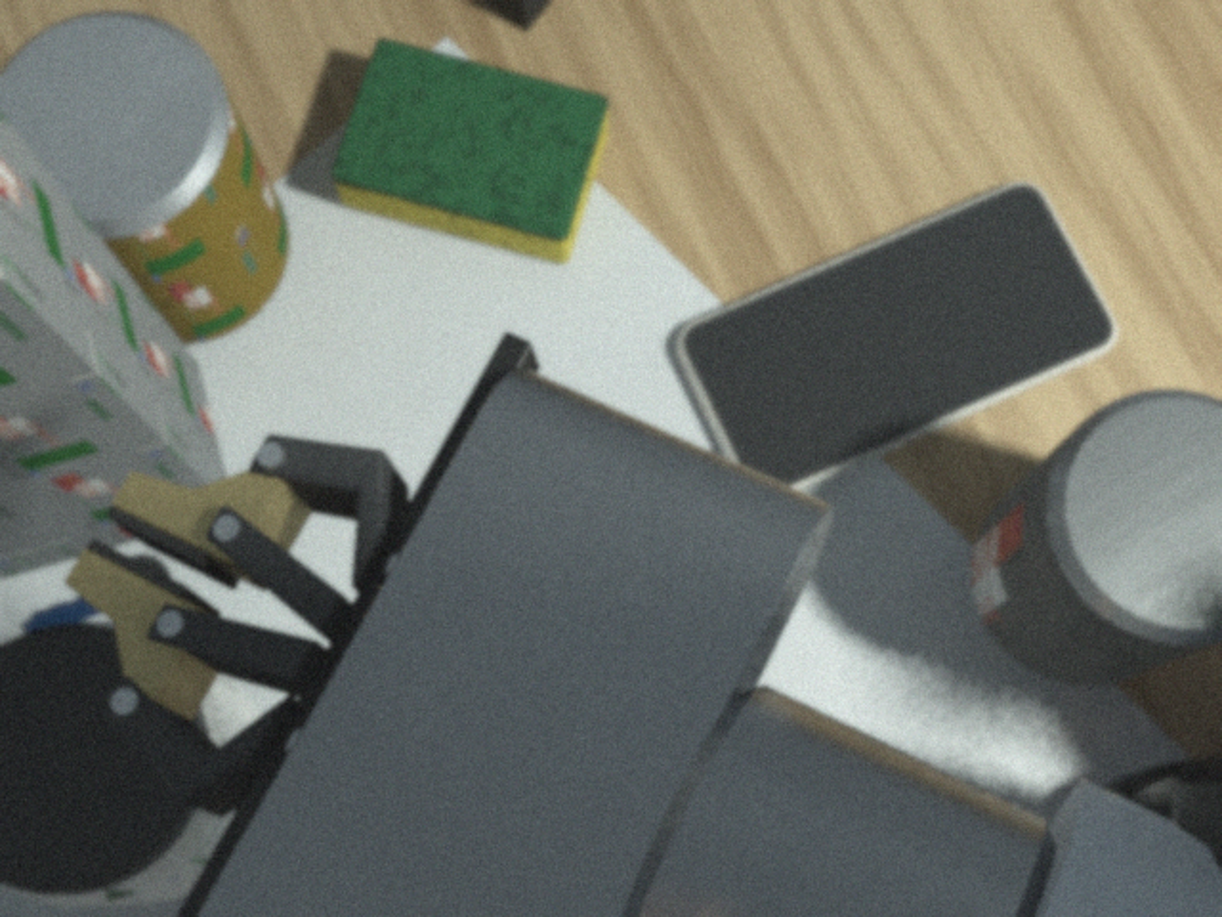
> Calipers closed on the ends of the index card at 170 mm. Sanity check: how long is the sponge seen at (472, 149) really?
88 mm
